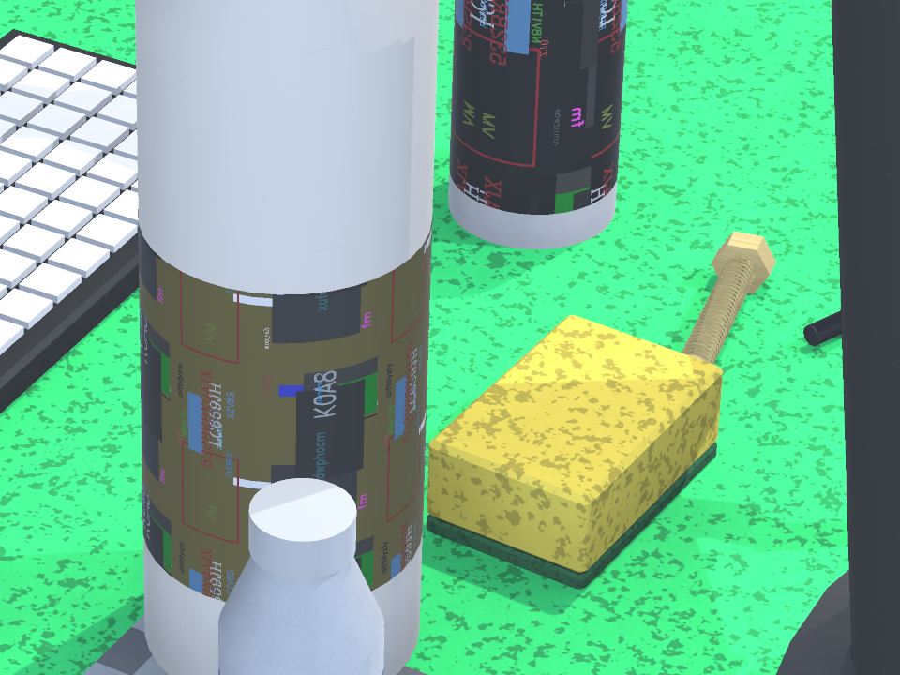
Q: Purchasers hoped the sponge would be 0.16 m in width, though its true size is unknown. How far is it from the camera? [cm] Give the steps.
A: Actual size ≈ 6.9 cm
Edges: (502, 377), (648, 523)
Apparent size = √((648 - 502)² + (523 - 377)²) = 206 px
Focal length ≈ 4170 px
Distance from the camera = focal length · actual size / apparent size = 4170 · 6.9 / 206 = 139.7 cm
